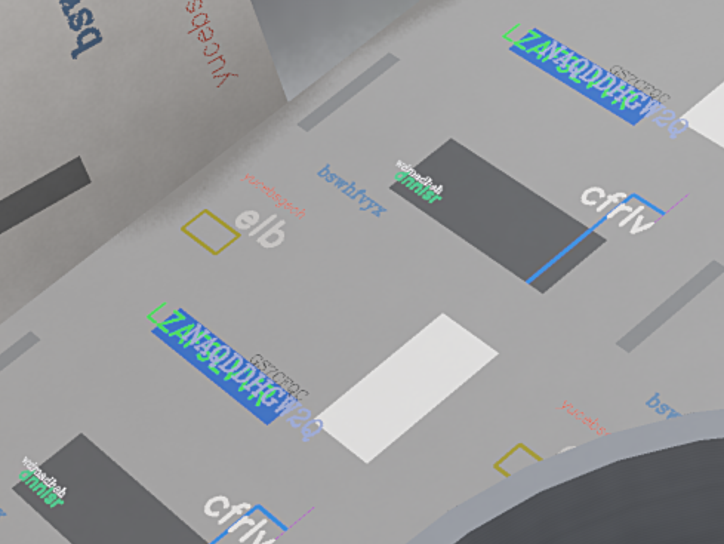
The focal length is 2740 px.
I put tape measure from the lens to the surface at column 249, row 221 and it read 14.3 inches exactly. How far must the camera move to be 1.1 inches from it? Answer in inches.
13.2 inches

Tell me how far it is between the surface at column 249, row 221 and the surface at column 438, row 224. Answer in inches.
1 inch

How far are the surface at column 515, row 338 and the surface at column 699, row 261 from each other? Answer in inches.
1 inch

